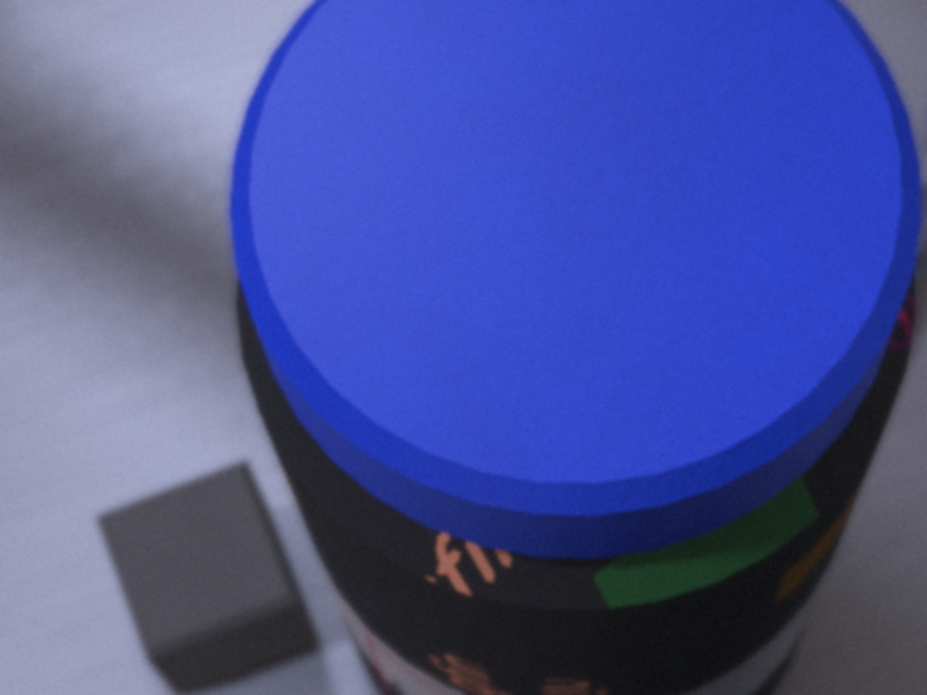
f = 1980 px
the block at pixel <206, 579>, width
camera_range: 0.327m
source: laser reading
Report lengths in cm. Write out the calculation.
Distance = 32.7 cm, as given
Edge pixels: (129, 608), (284, 549)
Span in the image = sqrt((284 - 129)^2 + (608 - 549)^2) = 166 px
Real span = distance * span in the image / focal length = 32.7 * 166 / 1980 = 2.7 cm
